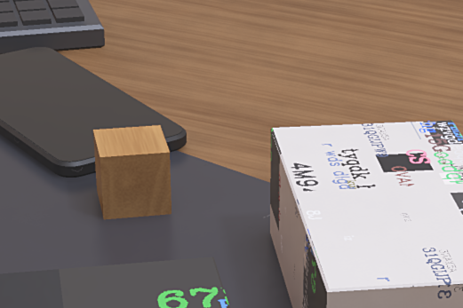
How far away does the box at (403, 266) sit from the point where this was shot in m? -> About 0.504 meters.
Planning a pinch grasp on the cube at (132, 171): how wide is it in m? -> About 0.032 meters.
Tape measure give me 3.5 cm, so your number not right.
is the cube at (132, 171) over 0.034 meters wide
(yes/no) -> Yes.
